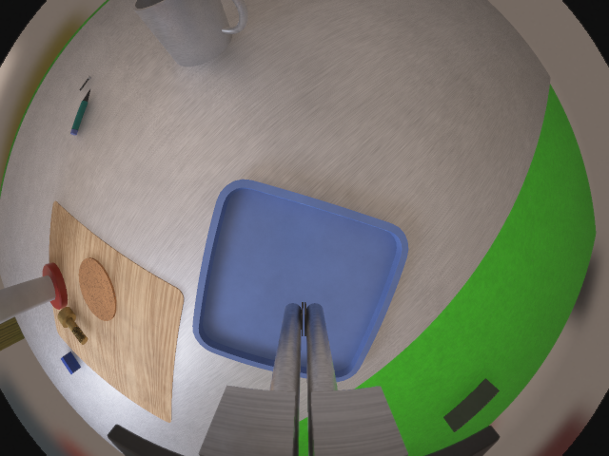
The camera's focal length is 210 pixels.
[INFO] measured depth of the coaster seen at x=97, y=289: 7.8 inches
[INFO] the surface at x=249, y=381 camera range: 8.6 inches
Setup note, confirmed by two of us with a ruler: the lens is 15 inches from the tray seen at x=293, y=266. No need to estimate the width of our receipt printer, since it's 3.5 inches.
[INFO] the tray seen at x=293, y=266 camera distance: 15 inches
